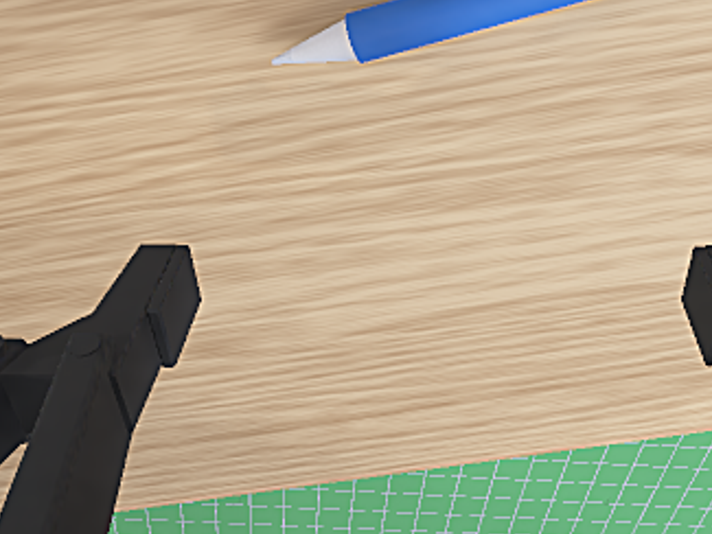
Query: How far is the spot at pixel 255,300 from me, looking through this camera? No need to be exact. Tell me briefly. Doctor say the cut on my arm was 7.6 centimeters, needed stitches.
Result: Its depth is about 28 centimeters.
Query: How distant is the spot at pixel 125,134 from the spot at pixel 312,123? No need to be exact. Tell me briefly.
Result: About 6 centimeters, straight-line.
